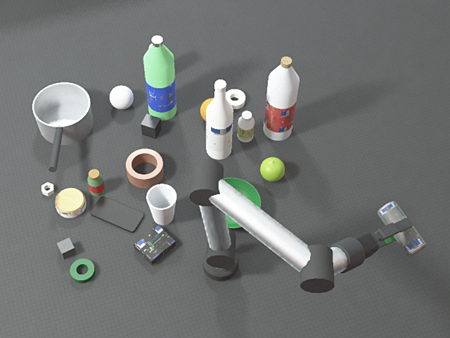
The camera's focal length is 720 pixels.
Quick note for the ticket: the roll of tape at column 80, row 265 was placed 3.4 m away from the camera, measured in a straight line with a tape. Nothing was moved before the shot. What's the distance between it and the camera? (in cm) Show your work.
Depth = 340.0 cm (your figure)
So the depth is 340.0 cm.
